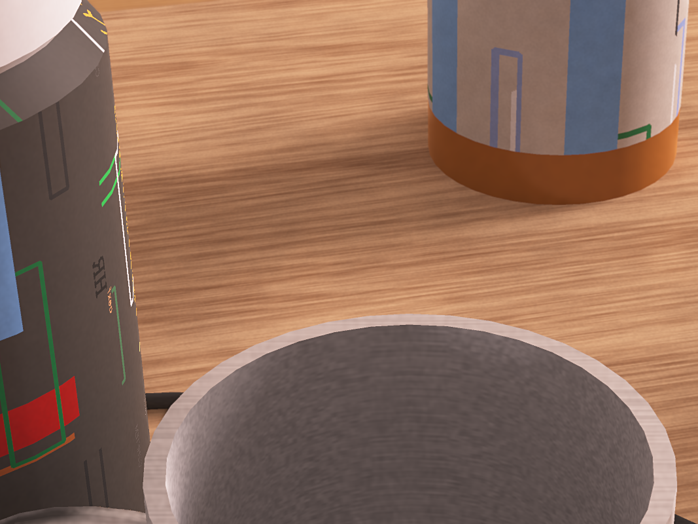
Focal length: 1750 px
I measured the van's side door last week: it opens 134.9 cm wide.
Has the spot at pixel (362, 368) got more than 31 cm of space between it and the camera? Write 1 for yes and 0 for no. 0
